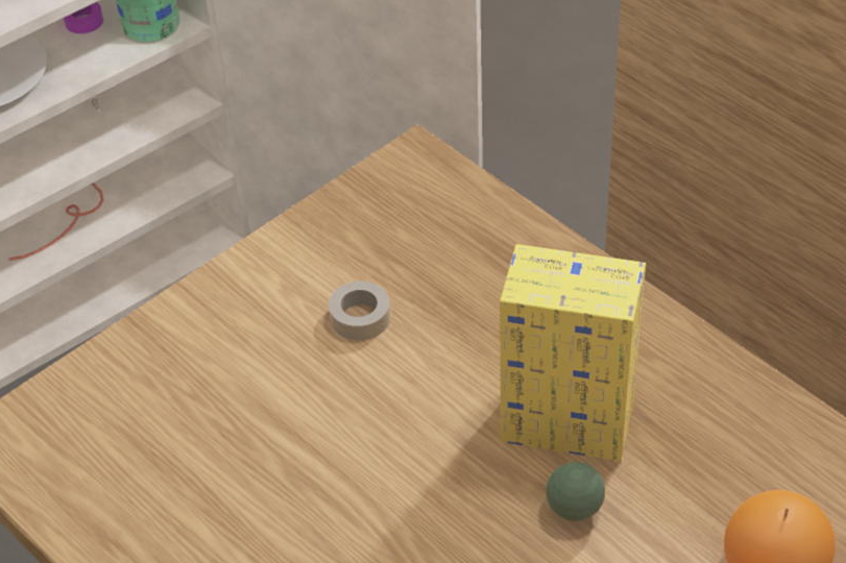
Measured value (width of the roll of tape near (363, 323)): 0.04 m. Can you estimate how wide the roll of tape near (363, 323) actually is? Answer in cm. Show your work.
Actual size = 4.0 cm (as stated)
So the width is 4.0 cm.
